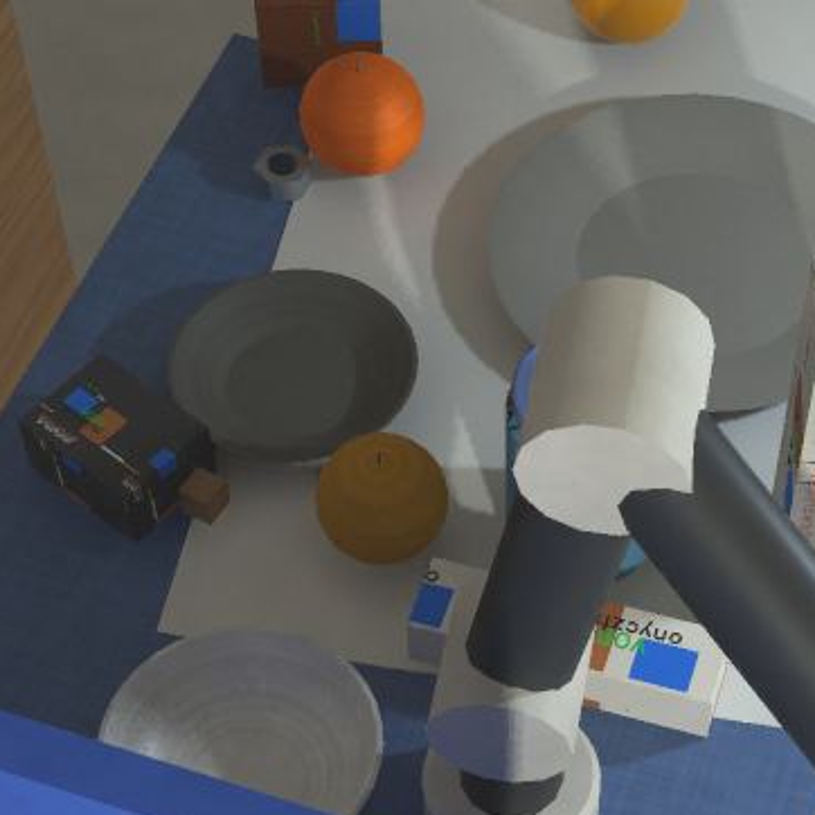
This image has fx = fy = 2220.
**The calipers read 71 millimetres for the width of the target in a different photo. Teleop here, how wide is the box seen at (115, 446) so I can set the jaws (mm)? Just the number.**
92

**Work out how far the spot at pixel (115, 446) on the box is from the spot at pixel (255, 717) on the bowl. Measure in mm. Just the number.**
178

